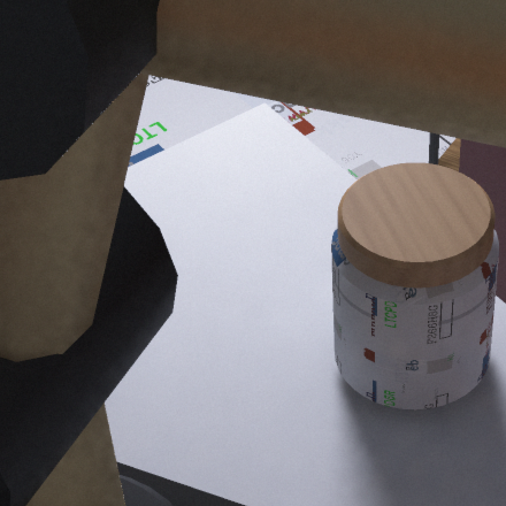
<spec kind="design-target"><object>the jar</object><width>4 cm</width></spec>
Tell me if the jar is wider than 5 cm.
Yep.

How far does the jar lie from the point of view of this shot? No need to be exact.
Around 59 cm.

